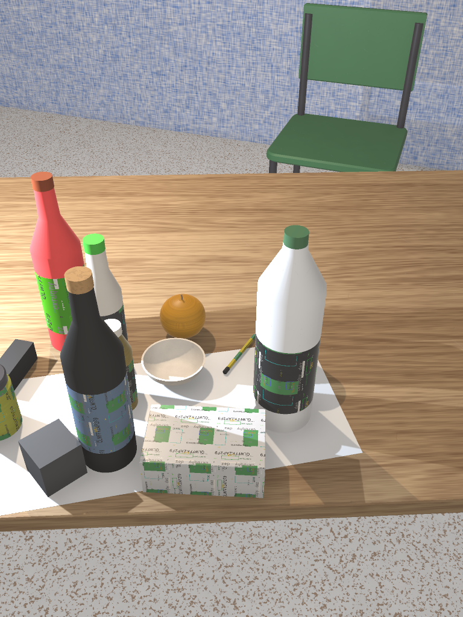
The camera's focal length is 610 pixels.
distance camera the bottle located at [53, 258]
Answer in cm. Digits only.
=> 90.2
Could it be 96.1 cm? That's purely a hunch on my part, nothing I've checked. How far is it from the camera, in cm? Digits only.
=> 90.2
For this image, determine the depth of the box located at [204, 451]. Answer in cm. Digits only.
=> 77.6
